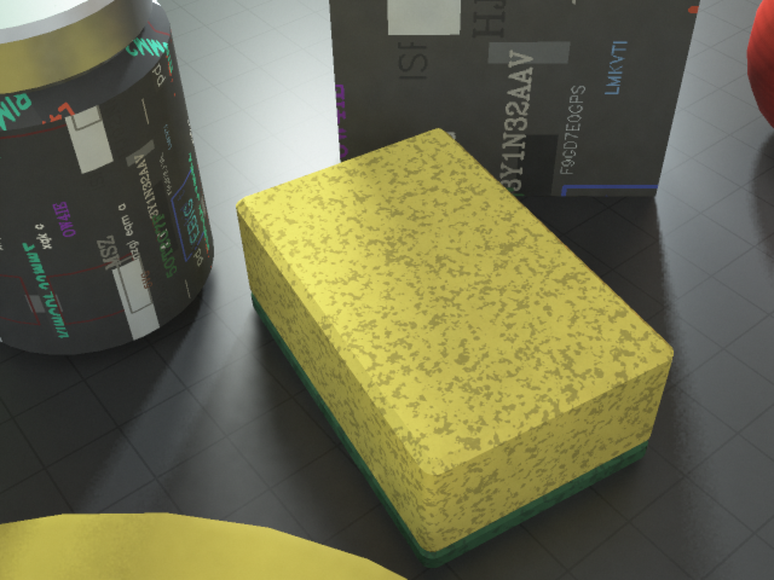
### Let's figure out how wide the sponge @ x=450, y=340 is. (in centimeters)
7.1

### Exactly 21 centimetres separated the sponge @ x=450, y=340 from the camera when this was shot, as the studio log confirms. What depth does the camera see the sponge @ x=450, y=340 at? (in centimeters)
21

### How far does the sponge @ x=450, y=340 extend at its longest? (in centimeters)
10.3

